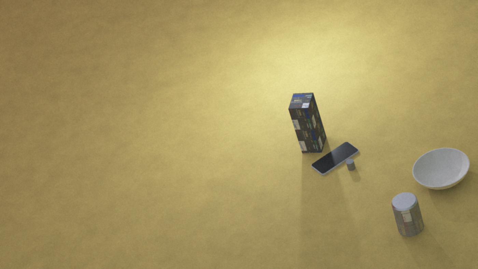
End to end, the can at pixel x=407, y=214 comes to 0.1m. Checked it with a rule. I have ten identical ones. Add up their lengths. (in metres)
1
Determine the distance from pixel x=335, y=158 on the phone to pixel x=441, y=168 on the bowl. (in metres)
0.26
